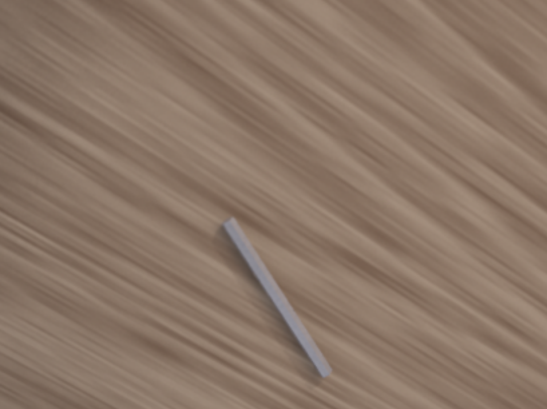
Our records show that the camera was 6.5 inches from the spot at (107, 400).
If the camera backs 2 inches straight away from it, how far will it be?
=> 8.5 inches
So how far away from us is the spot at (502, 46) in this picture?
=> roughly 5.5 inches
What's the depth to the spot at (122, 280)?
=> roughly 6.1 inches
